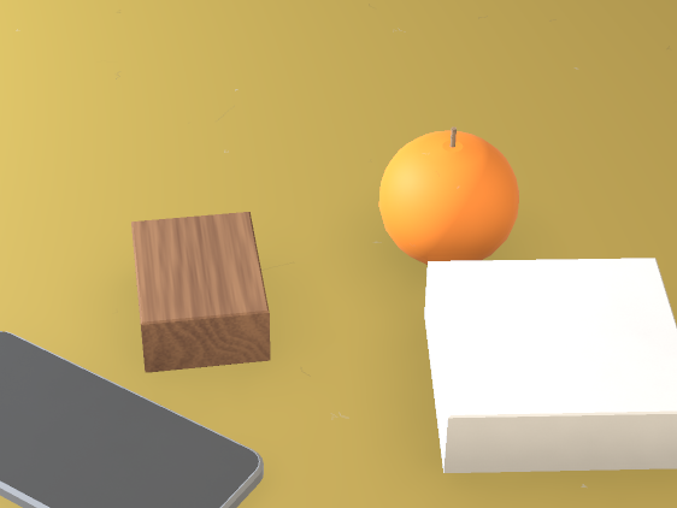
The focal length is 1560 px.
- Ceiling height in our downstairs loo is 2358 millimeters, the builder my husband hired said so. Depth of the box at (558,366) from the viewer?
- 659 millimeters
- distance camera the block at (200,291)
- 700 millimeters
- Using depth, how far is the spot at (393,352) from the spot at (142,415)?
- 121 millimeters
